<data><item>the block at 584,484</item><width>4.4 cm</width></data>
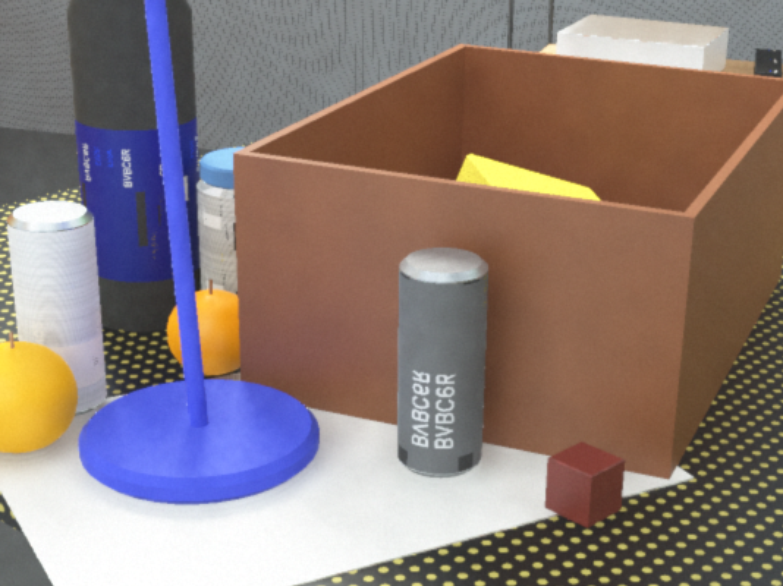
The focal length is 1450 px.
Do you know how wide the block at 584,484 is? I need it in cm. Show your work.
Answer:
Actual size = 4.4 cm (from the question)
Answer: 4.4 cm
